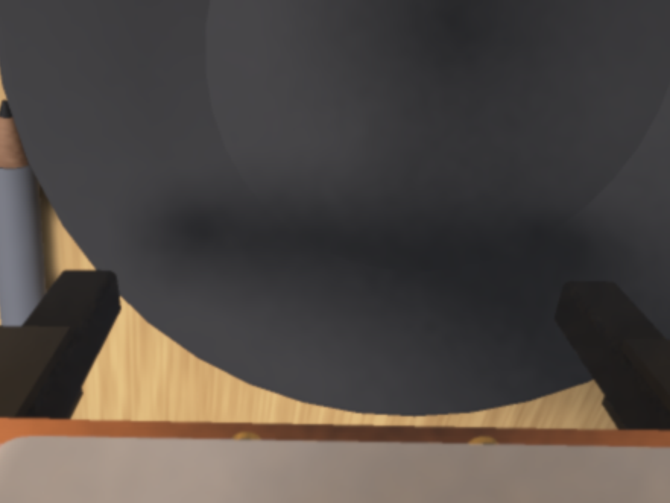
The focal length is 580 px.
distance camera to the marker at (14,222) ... 19.1 cm
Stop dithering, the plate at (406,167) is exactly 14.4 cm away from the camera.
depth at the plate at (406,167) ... 14.4 cm
